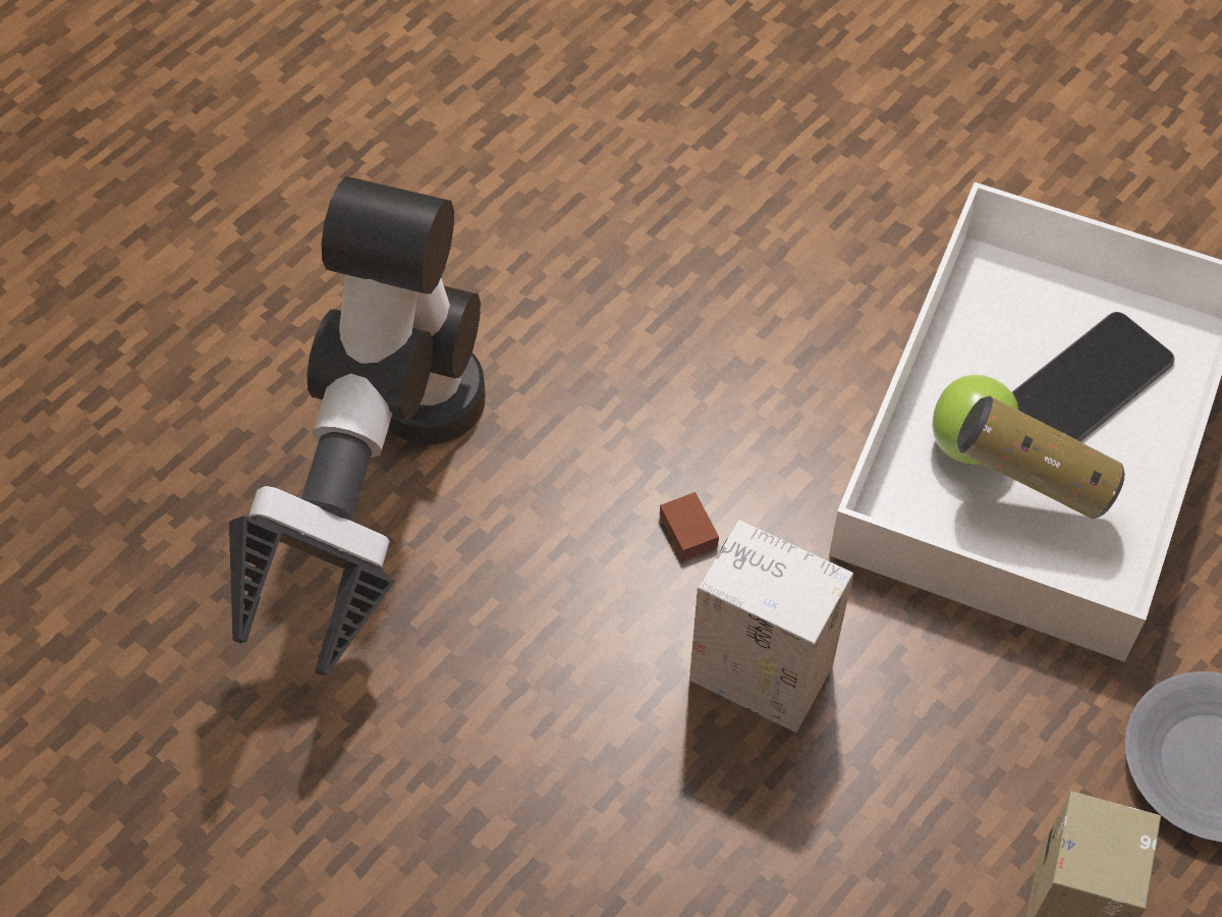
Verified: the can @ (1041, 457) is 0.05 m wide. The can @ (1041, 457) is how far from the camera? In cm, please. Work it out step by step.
Actual span ≈ 5.0 cm (as stated)
Endpoints: (1027, 485), (1055, 429)
Span in the image = sqrt((1055 - 1027)^2 + (485 - 429)^2) = 63 px
Focal length ≈ 2000 px
Distance = focal length * actual span / span in the image = 2000 * 5.0 / 63 = 158.7 cm
